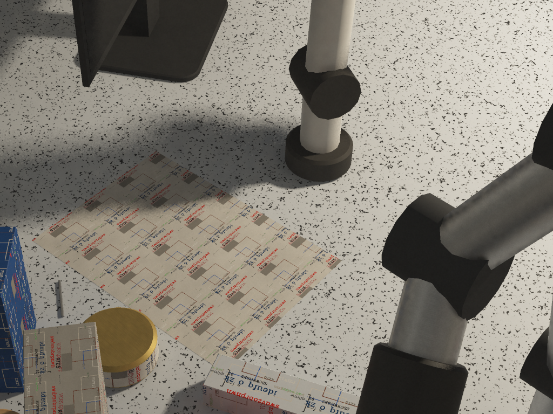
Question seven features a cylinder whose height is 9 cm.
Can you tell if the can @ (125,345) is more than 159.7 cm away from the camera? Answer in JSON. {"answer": false}
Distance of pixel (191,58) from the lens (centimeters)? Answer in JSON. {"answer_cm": 144.5}
